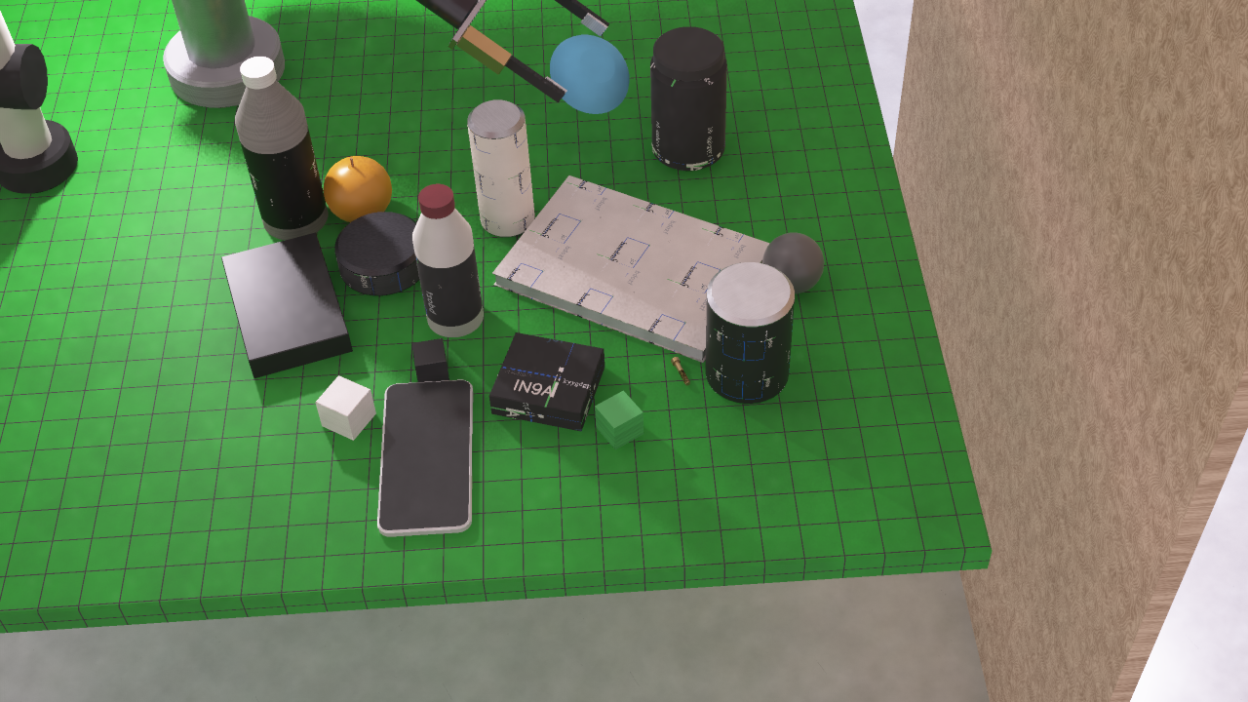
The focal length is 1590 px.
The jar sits 152 cm from the camera.
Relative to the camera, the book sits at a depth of 149 cm.
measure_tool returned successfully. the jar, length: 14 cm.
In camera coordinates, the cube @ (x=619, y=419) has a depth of 134 cm.
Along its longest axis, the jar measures 14 cm.
